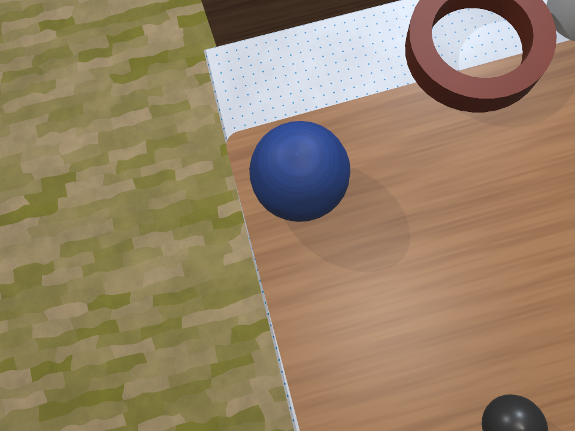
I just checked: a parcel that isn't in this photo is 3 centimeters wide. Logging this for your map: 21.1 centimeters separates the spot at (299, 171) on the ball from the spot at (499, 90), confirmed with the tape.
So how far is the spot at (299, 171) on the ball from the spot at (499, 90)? Based on your figure, 21.1 centimeters.
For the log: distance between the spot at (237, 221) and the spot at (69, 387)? It comes to 65.1 centimeters.
